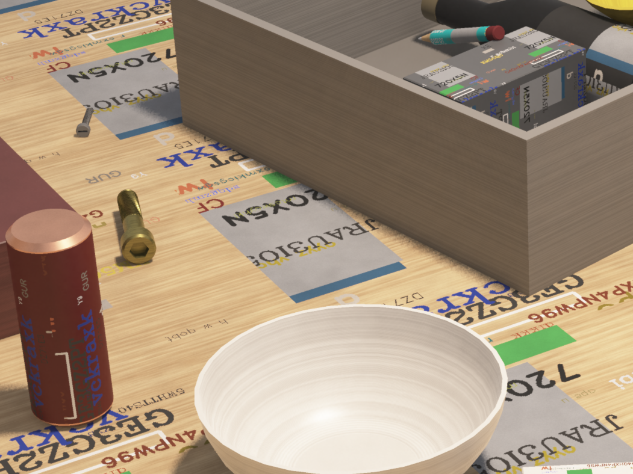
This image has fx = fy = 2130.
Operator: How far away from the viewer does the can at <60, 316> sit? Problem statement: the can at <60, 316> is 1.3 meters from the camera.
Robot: It's 1.3 meters away.
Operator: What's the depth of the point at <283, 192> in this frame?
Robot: The camera is 1.607 meters from the point at <283, 192>.
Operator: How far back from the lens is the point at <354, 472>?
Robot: 1.167 meters from the camera.
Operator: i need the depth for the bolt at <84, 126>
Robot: It's 1.708 meters away.
